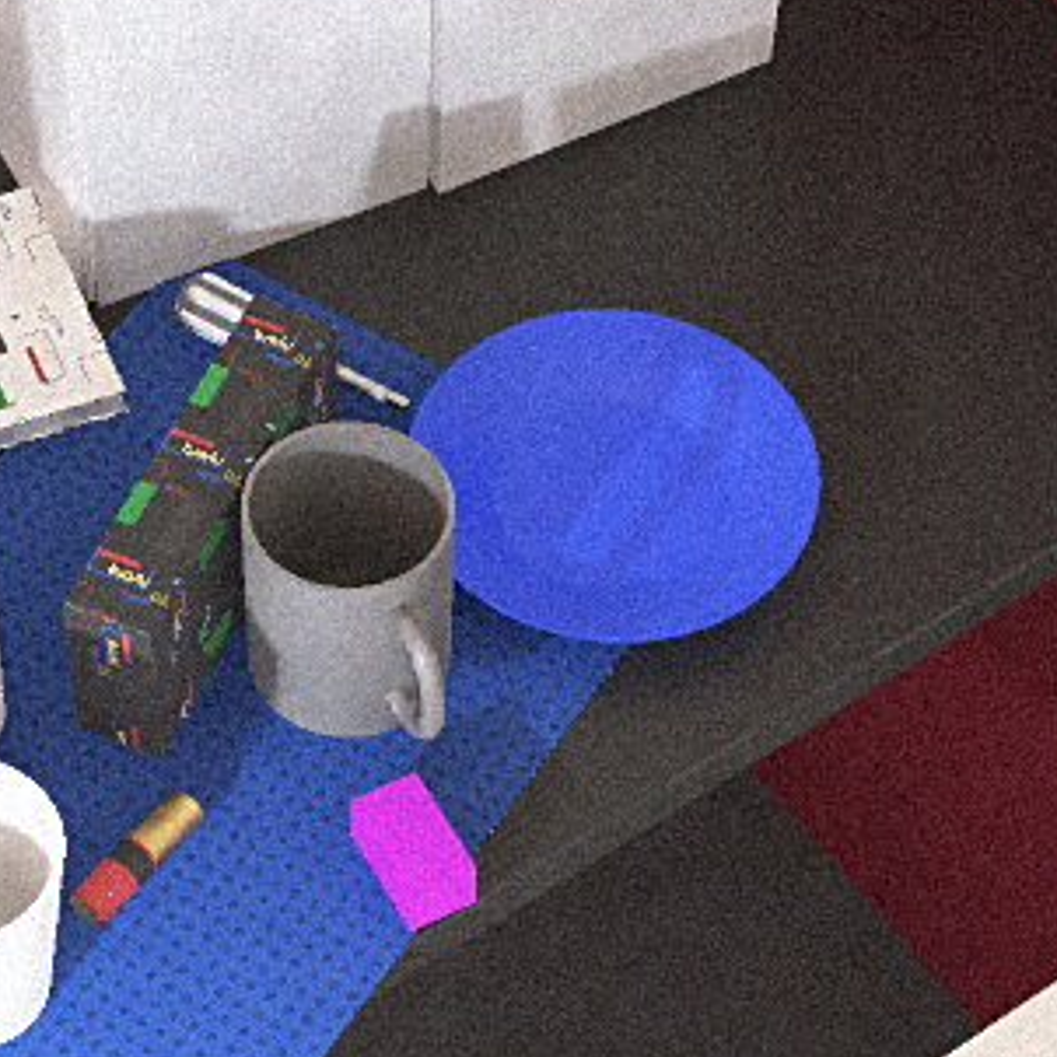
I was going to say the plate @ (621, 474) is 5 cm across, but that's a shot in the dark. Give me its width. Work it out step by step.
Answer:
Depth ≈ 158.7 cm
Edges: (457, 524), (801, 415)
Apparent size = √((801 - 457)² + (524 - 415)²) = 361 px
Focal length ≈ 3550 px
Physical size = depth · apparent size / focal length = 158.7 · 361 / 3550 = 16.1 cm
